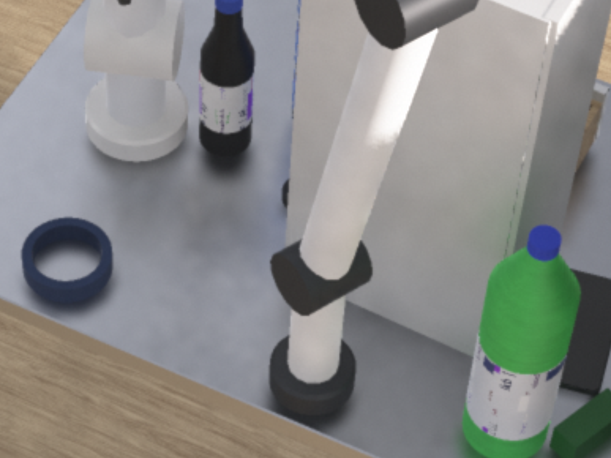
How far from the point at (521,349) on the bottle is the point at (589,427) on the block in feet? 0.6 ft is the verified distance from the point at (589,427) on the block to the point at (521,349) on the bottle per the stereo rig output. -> 0.6 ft
